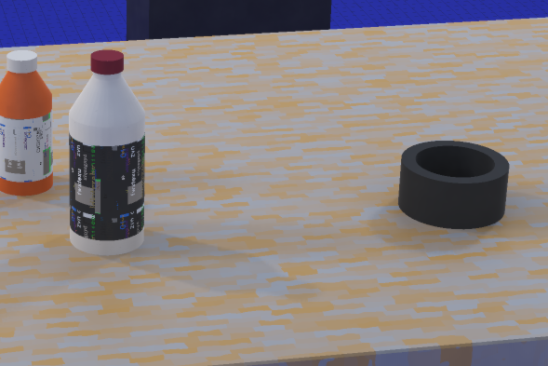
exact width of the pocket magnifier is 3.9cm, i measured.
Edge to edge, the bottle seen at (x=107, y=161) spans 7cm.
